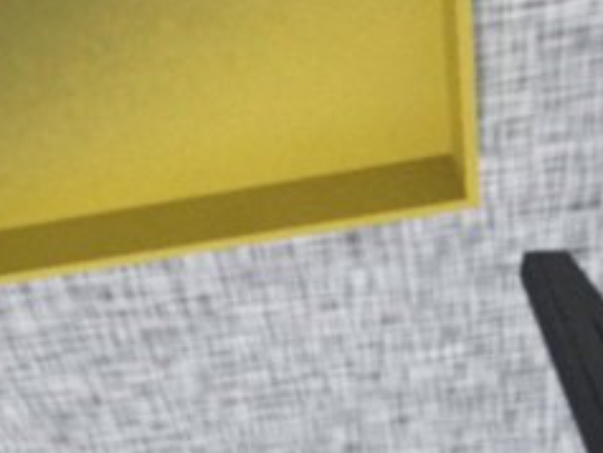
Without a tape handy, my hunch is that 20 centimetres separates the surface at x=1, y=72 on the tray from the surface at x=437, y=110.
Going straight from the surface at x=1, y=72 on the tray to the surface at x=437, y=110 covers 17 centimetres.
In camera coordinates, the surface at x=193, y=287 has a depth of 46 centimetres.
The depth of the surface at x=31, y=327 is 47 centimetres.
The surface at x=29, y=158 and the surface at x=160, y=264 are 8 centimetres apart.
